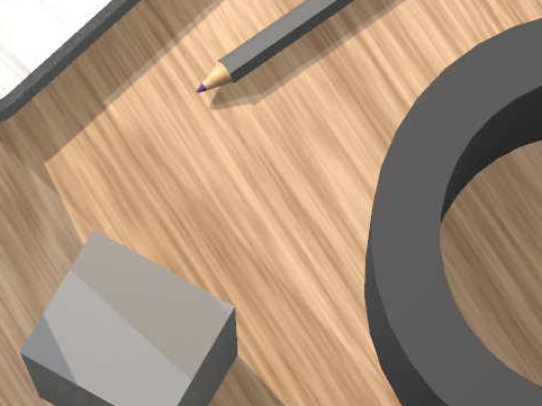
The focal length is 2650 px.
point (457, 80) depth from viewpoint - 60.2 centimeters
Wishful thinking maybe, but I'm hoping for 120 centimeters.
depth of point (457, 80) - 60.2 centimeters
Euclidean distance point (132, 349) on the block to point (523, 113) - 10.9 centimeters
